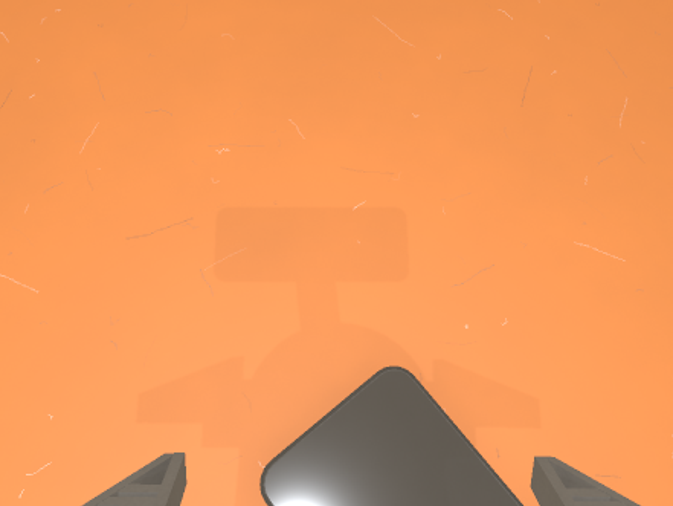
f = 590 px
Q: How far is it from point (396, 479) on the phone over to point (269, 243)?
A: Approximately 107 mm.
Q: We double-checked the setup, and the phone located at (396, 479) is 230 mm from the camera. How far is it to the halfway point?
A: 115 mm.
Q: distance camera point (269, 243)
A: Approximately 270 mm.
